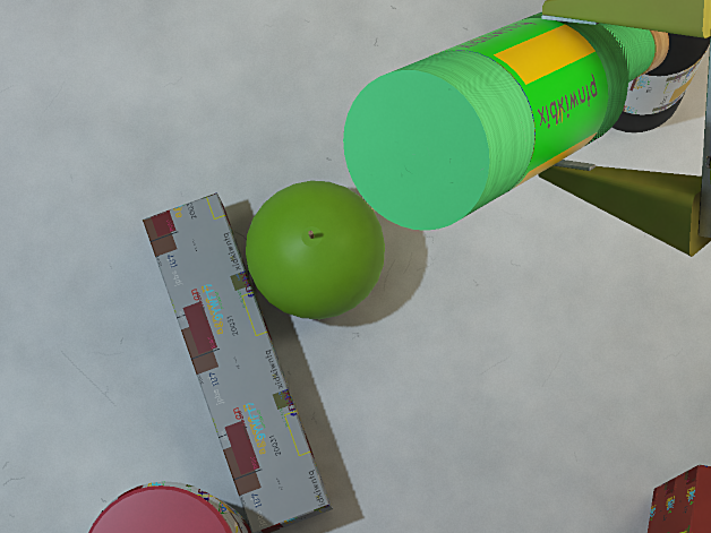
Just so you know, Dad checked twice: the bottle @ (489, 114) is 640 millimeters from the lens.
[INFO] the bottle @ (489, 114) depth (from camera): 640 millimeters
